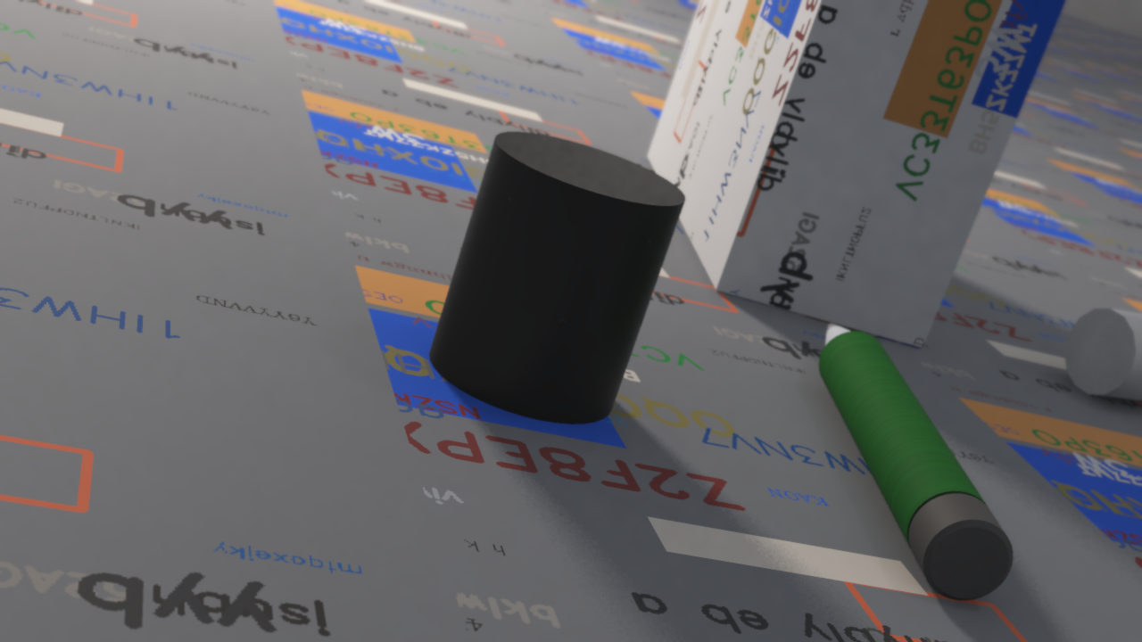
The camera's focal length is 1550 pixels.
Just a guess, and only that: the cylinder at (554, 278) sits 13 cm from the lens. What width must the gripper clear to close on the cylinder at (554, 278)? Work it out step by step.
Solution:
Depth ≈ 29.8 cm
Edges: (461, 249), (645, 311)
Size in pixels = √((645 - 461)² + (311 - 249)²) = 194 px
Real size = depth × size in pixels / focal length = 29.8 × 194 / 1550 = 3.7 cm
